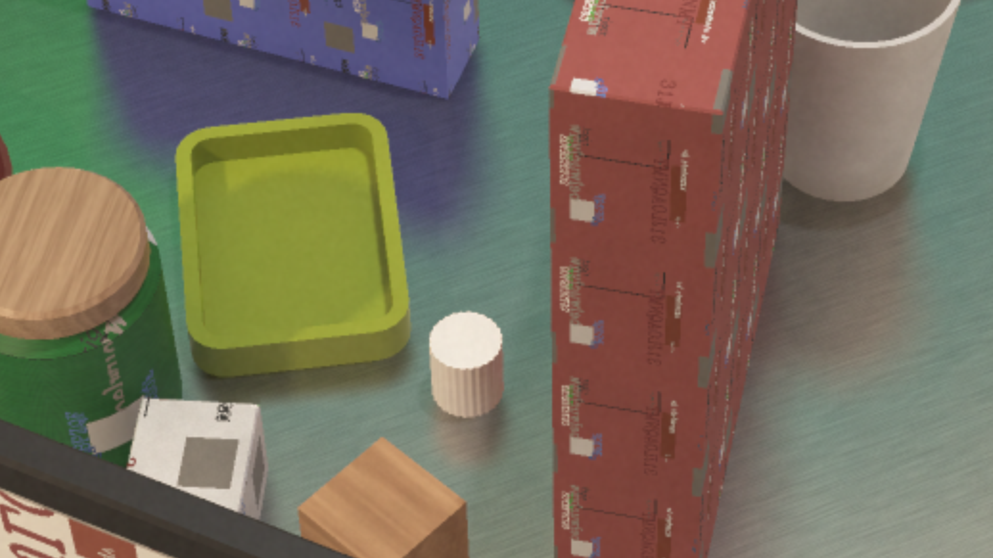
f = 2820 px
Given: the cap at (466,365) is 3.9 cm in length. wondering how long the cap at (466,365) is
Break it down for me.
Physical size = 3.9 cm, as given
Answer: 3.9 cm
